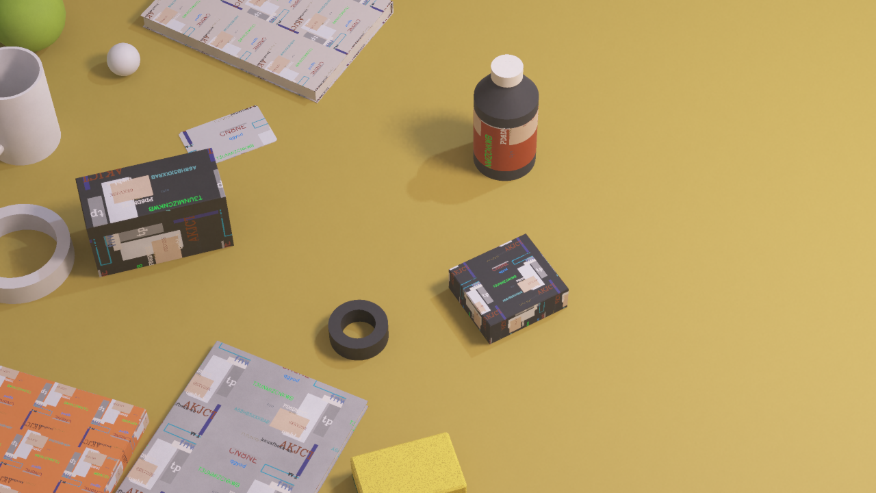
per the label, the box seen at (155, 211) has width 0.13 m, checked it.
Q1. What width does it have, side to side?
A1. 0.13 m

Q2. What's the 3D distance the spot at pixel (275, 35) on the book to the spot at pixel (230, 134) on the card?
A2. 0.13 m

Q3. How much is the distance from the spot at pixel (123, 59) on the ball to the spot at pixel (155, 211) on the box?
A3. 0.25 m

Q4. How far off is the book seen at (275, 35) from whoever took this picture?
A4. 1.83 m

